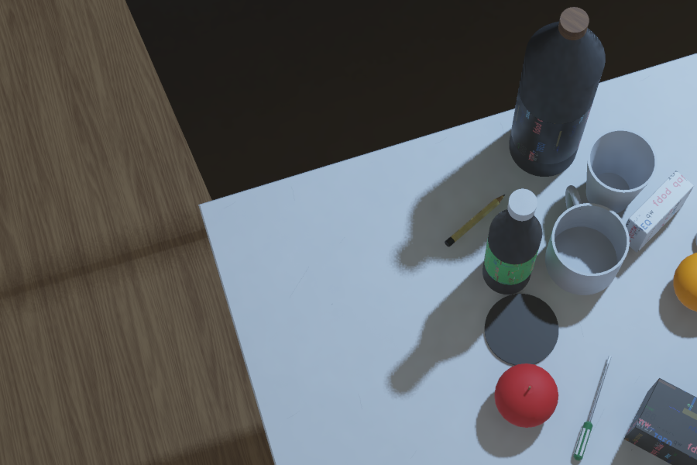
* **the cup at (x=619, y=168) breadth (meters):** 0.08
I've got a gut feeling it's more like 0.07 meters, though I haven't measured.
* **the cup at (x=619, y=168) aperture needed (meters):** 0.08
